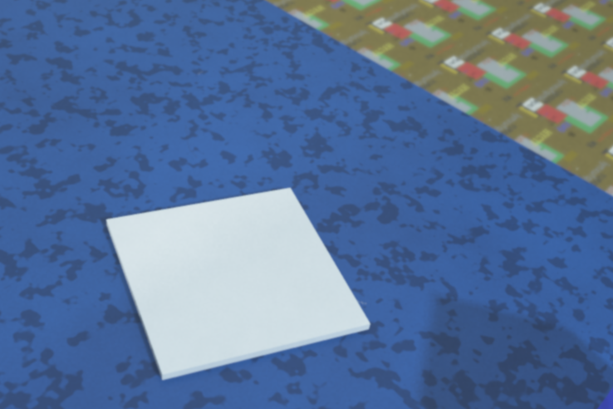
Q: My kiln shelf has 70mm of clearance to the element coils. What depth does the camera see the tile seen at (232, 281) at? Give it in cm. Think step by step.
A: Real size ~ 5.6 cm
Endpoints: (134, 300), (327, 252)
Apparent size = sqrt((327 - 134)**2 + (300 - 252)**2) = 199 px
Focal length ~ 790 px
Distance = focal length * real size / apparent size = 790 * 5.6 / 199 = 22.2 cm
